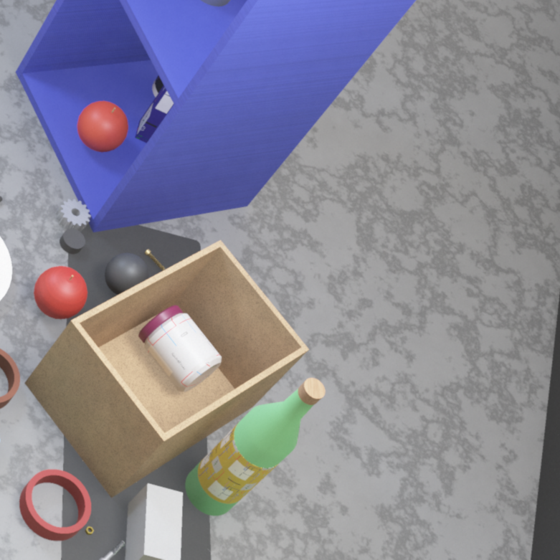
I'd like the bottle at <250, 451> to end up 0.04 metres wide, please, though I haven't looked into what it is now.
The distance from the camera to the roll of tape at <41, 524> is 2.18 metres.
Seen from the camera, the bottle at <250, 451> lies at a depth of 2.2 metres.
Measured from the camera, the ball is 2.43 metres away.
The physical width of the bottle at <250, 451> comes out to 0.07 metres.
